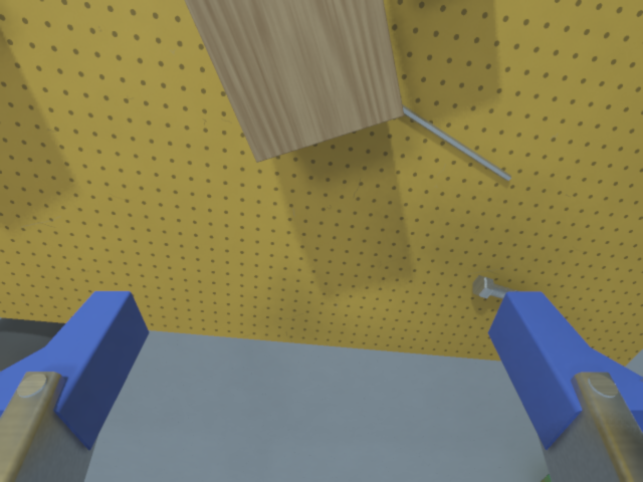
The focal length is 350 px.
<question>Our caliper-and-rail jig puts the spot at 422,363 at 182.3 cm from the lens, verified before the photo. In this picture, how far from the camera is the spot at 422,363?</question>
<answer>182.3 cm</answer>
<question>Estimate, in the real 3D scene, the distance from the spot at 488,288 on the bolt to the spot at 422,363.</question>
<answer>169.7 cm</answer>
